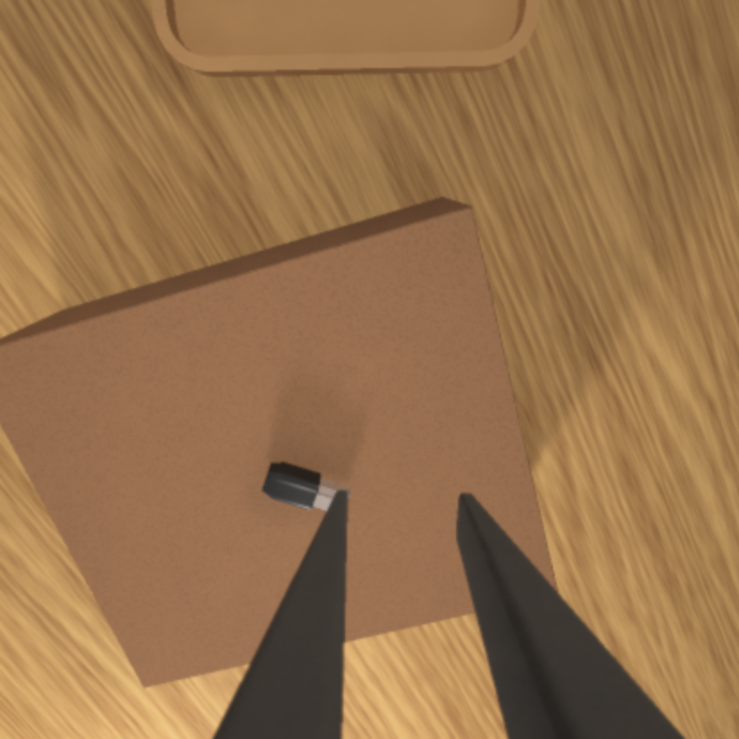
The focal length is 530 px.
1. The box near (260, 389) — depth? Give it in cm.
24 cm
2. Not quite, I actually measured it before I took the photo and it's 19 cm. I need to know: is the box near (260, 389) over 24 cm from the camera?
No
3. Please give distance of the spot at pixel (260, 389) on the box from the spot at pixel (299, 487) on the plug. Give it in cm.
4 cm
